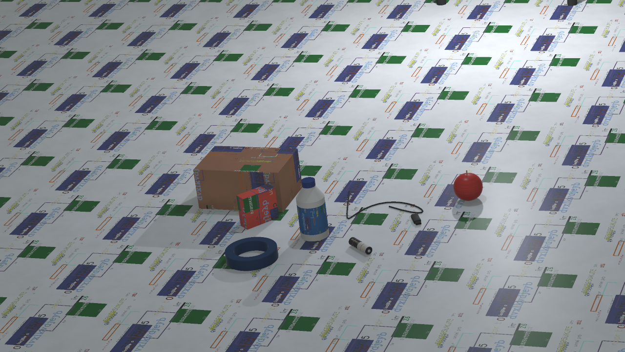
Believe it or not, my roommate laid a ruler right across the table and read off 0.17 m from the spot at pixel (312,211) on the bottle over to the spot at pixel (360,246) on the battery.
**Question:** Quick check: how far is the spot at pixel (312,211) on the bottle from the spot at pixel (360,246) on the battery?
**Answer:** Based on your figure, 0.17 m.

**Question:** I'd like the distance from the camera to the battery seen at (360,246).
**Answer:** 4.95 m from the camera.

